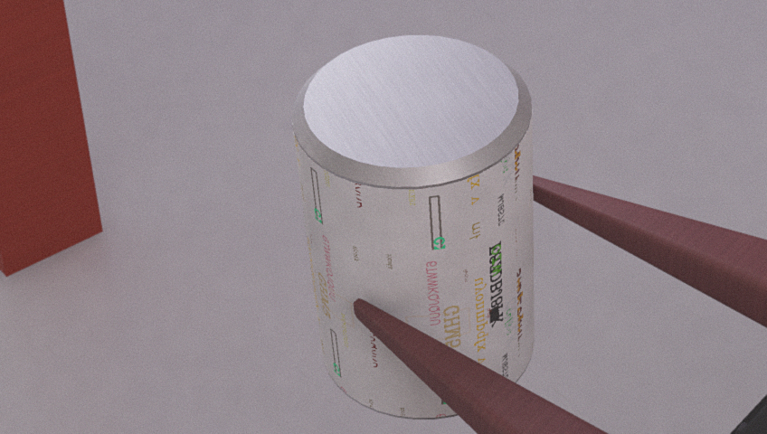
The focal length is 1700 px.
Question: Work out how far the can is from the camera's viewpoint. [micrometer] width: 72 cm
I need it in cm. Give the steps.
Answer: 72 cm can't be right, so I'll go by the picture.
Actual size: about 7.2 cm
Opposite edges: (306, 228), (533, 226)
Size in pixels = sqrt((533 - 306)^2 + (228 - 226)^2) = 227 px
Distance = focal length * actual size / size in pixels = 1700 * 7.2 / 227 = 53.9 cm
